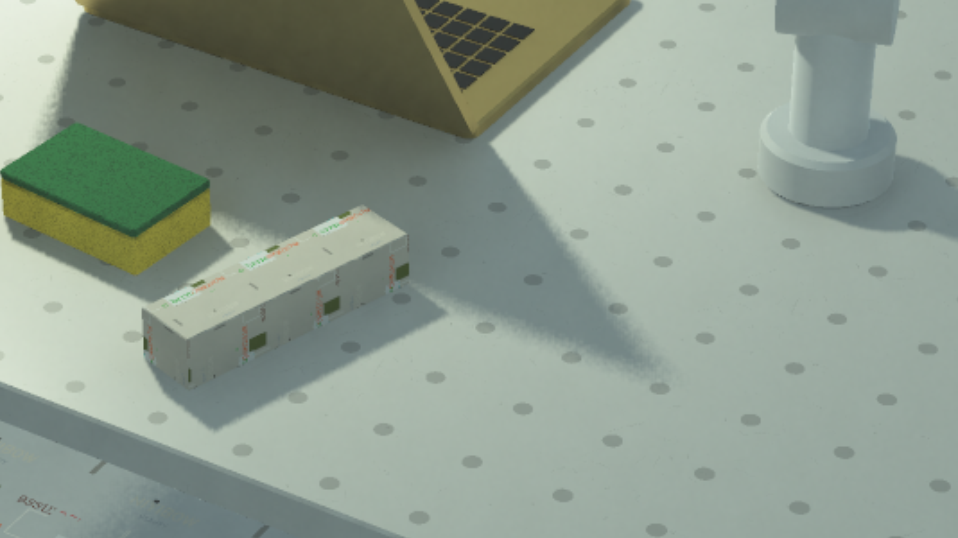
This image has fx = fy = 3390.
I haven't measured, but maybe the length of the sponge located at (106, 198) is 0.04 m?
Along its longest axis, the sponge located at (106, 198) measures 0.12 m.
